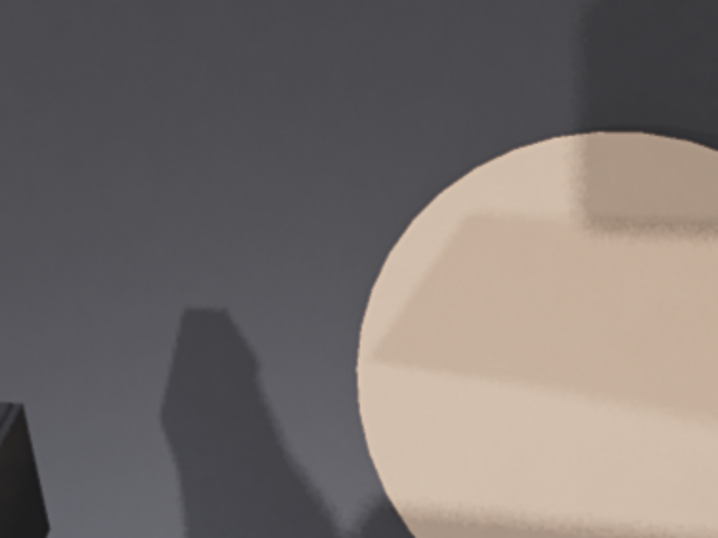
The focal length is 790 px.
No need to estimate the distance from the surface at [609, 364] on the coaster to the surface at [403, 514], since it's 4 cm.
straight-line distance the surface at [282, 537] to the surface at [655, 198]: 8 cm
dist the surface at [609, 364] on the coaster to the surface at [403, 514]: 4 cm
